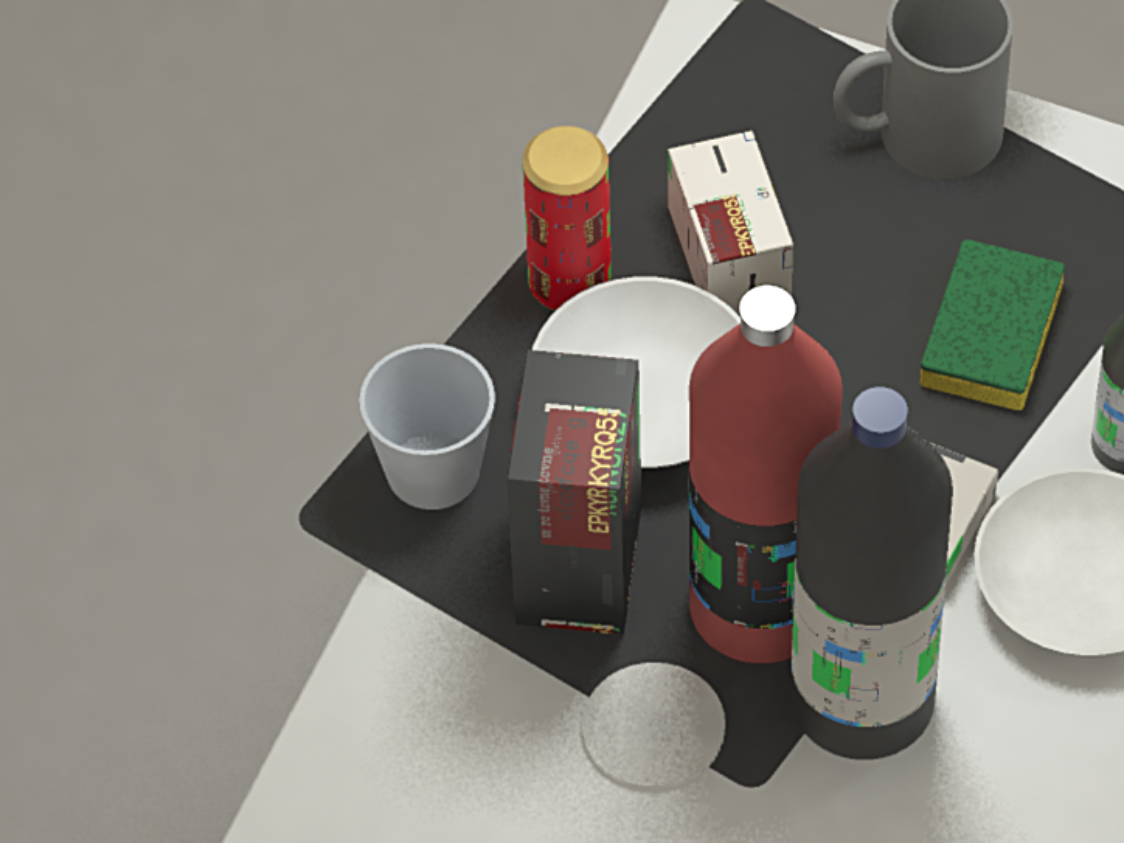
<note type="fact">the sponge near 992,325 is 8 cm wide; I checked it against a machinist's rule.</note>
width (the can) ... 6 cm
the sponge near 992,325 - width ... 8 cm
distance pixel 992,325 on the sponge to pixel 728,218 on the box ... 21 cm
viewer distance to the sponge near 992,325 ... 338 cm
